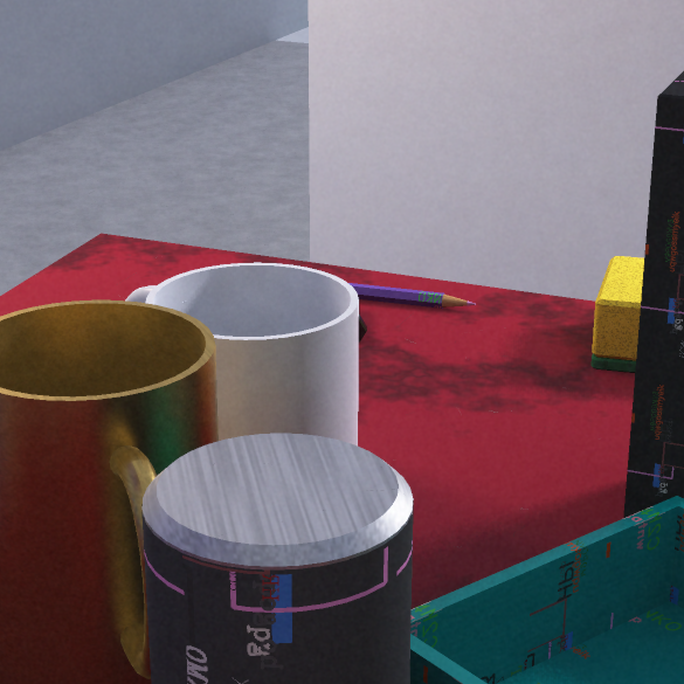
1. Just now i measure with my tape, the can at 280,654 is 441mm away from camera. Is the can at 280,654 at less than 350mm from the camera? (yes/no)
No
